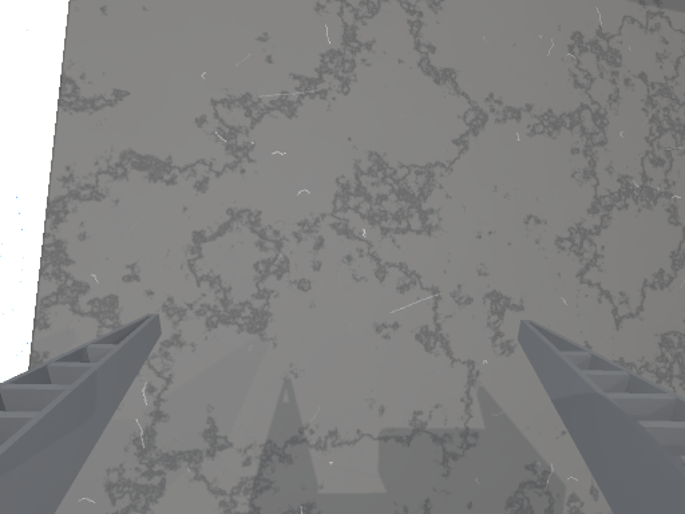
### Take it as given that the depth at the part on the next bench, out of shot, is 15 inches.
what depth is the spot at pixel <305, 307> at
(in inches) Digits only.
10.1

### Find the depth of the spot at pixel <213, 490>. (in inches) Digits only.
9.3

